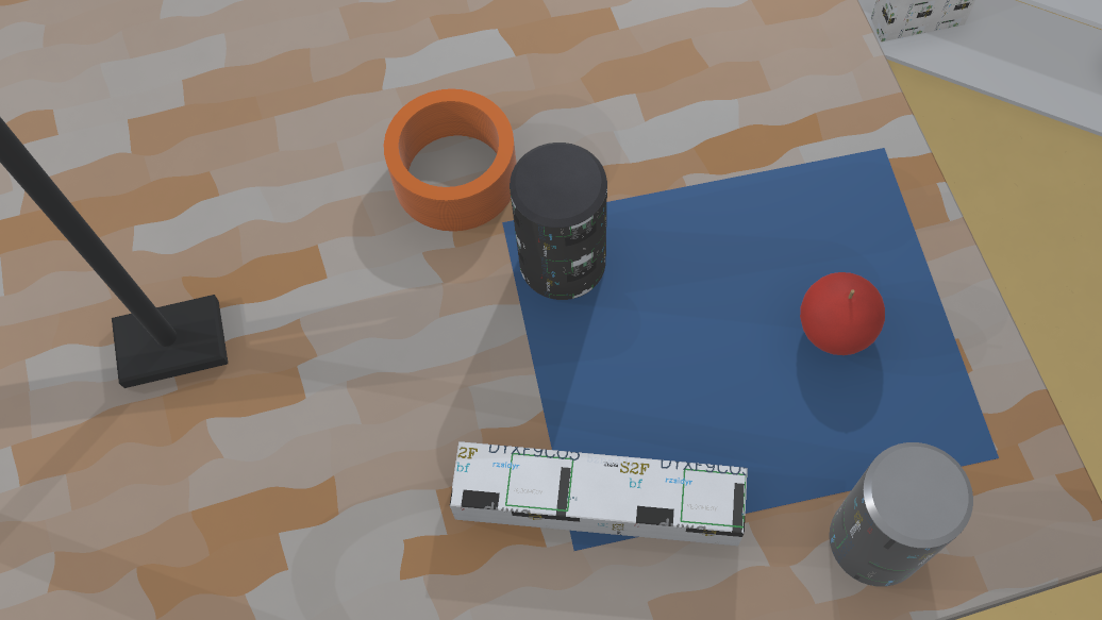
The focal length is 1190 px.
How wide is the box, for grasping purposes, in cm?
5.2
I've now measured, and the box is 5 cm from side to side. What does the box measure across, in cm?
5
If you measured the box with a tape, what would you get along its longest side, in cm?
19.1
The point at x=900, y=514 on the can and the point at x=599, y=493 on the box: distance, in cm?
19.4
